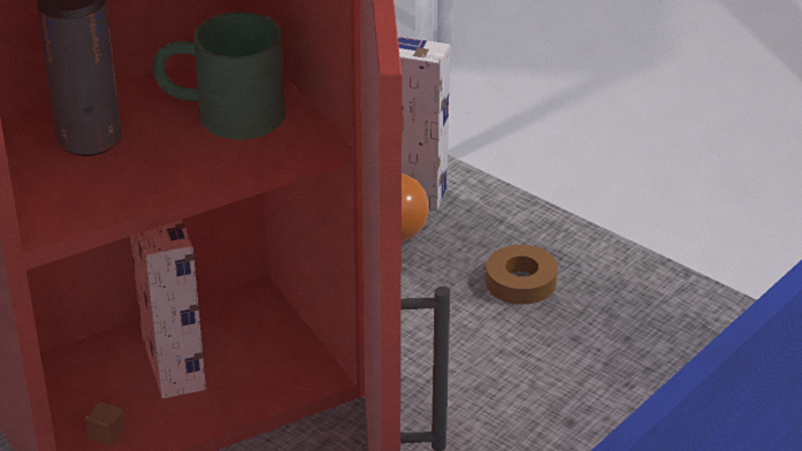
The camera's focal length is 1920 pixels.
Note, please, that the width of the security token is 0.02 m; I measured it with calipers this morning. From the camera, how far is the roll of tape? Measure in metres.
1.82 m
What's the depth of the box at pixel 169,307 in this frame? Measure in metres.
1.66 m
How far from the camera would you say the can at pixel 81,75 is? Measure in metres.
1.5 m
